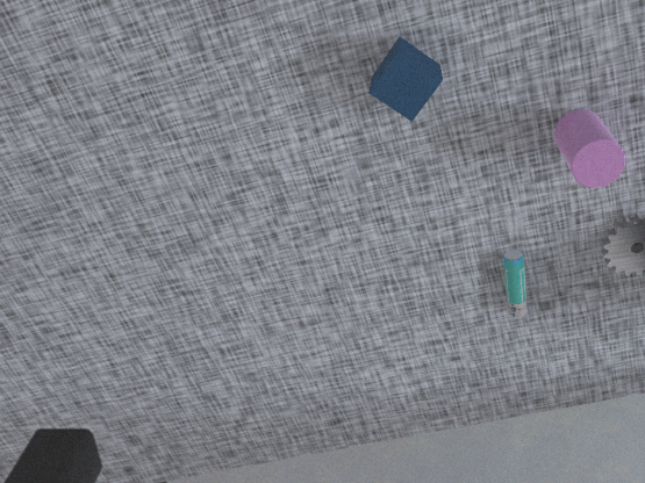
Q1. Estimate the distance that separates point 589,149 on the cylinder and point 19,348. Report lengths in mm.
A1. 459

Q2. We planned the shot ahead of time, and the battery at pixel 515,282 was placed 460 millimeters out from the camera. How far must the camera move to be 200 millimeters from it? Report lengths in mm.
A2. 260

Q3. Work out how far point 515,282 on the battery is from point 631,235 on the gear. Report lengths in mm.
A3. 85

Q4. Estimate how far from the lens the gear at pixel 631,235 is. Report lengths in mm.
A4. 438

